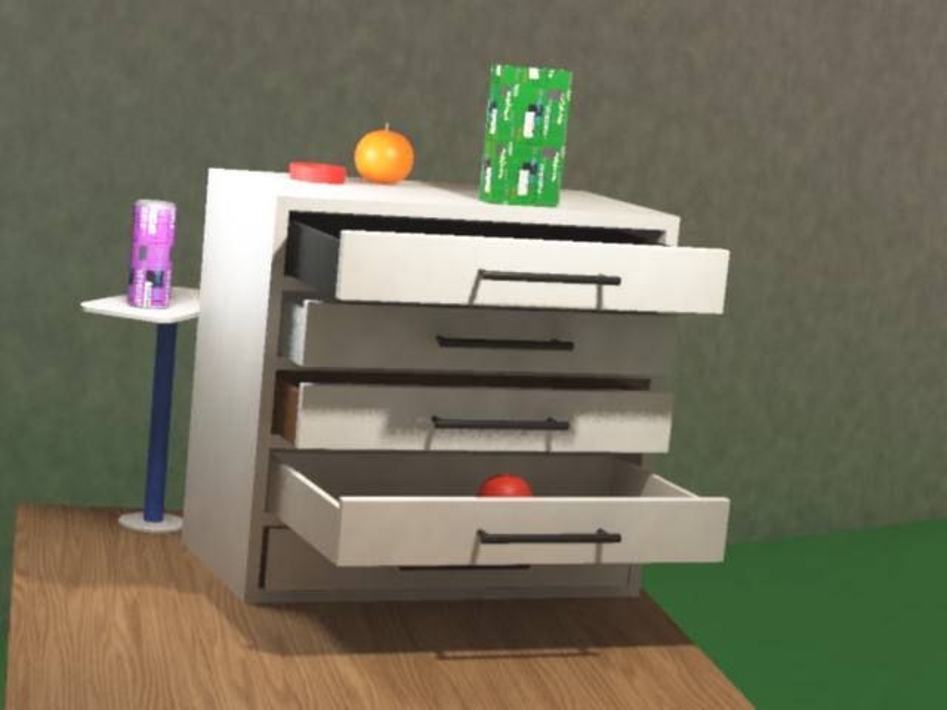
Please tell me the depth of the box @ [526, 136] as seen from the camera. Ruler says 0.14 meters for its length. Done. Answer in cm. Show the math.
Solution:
Real span ≈ 14.0 cm (given)
Endpoints: (518, 204), (532, 68)
Apparent span = √((532 − 518)² + (204 − 68)²) = 137 px
Focal length ≈ 2260 px
Depth = focal length × real span ÷ apparent span = 2260 × 14.0 ÷ 137 = 230.9 cm
